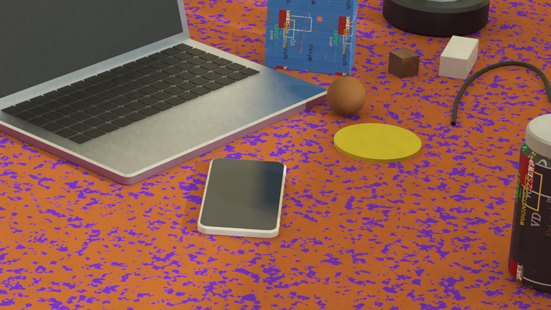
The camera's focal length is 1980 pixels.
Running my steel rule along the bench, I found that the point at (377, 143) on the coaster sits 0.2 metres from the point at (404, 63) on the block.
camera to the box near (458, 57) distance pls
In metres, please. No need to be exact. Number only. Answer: 2.3
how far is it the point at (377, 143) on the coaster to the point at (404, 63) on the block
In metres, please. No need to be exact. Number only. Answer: 0.2
